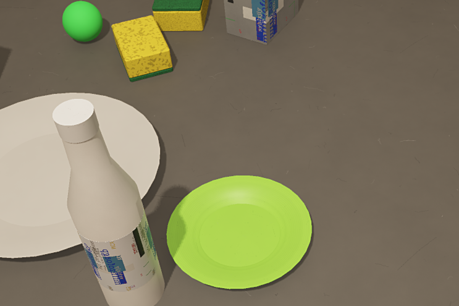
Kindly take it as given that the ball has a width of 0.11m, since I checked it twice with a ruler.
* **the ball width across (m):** 0.11
